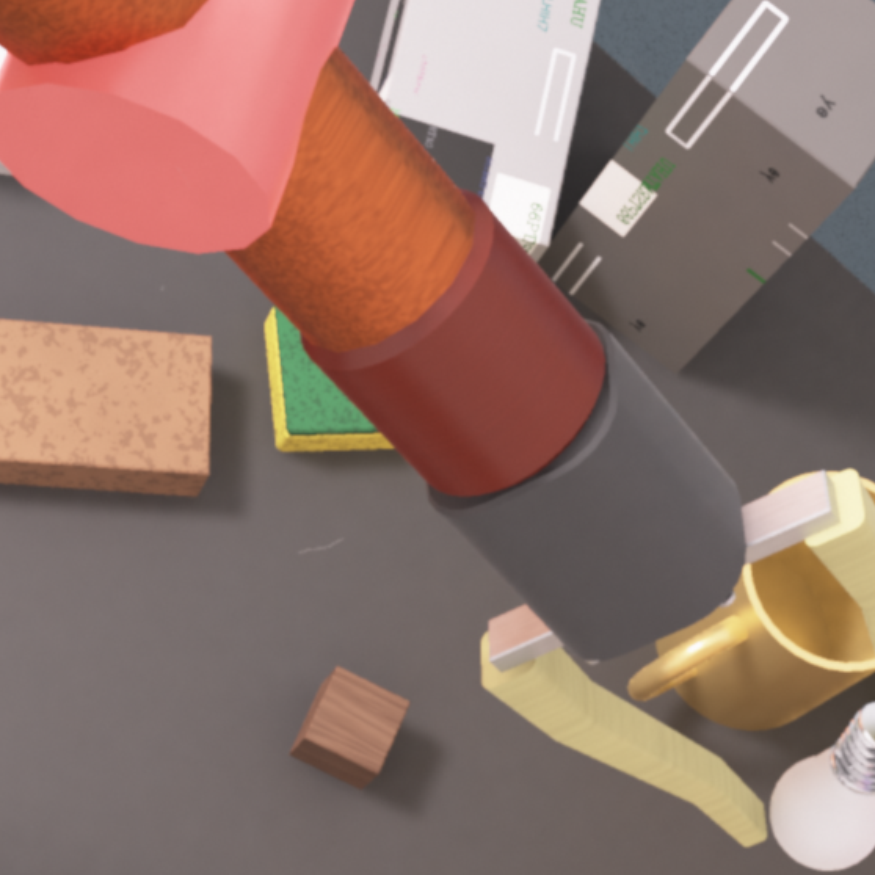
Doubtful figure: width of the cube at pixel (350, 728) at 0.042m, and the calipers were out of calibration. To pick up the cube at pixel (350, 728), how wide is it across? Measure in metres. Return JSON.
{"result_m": 0.034}

